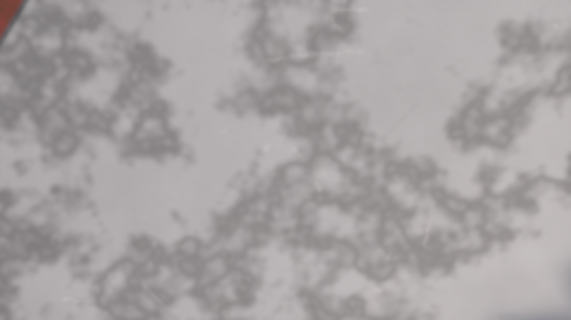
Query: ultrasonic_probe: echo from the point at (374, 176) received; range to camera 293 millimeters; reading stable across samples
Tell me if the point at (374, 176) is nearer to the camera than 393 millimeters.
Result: Yes
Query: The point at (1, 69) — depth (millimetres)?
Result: 254 millimeters
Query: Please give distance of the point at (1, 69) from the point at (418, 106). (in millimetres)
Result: 158 millimeters
